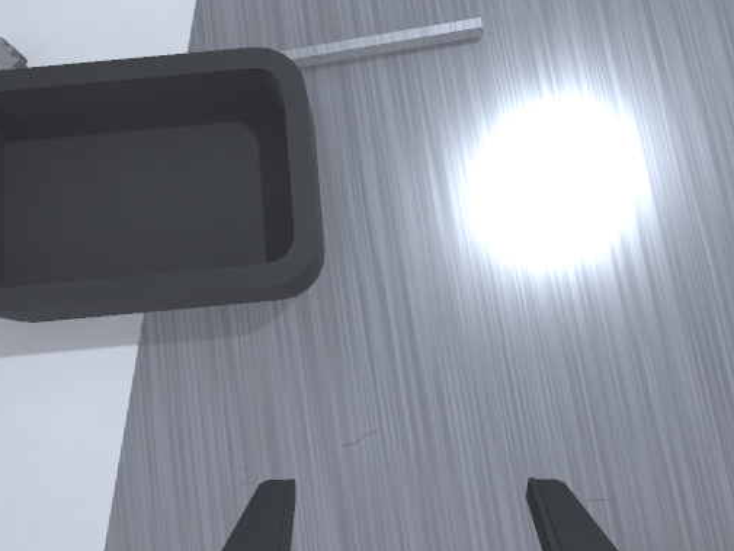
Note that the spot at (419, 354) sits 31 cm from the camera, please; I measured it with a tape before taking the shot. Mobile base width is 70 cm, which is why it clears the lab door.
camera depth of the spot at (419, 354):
31 cm
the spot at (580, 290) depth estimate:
31.4 cm
